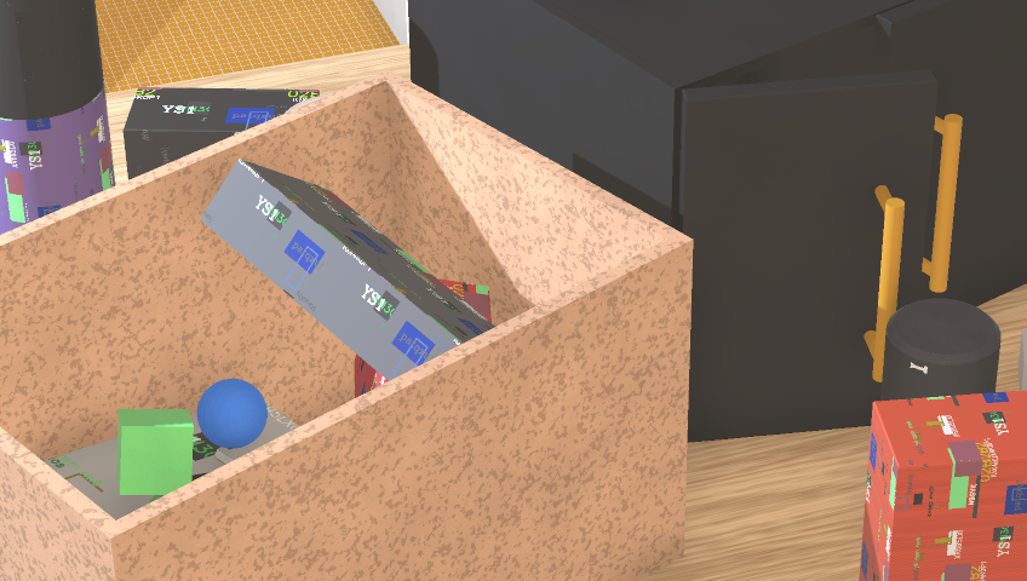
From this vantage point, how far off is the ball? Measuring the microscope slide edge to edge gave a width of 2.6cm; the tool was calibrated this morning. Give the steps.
Real size: about 3.9 cm
Edges: (198, 413), (267, 413)
Size in the image = 267 - 198 = 69 px
Focal length: about 2640 px
Distance = focal length * real size / size in the image = 2640 * 3.9 / 69 = 149.2 cm
